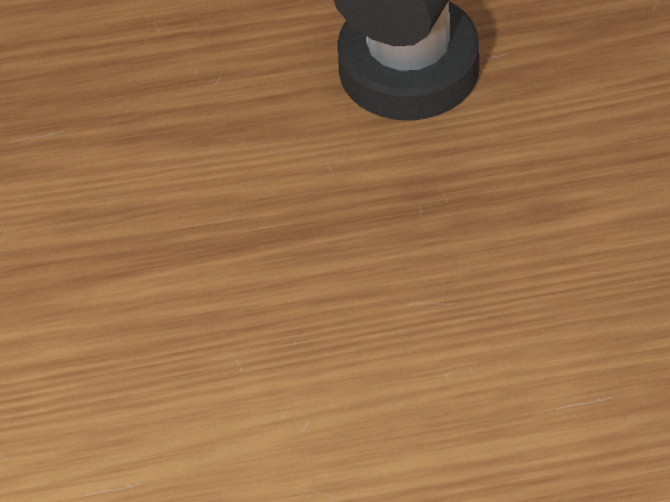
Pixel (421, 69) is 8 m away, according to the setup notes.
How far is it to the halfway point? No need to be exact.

4 m

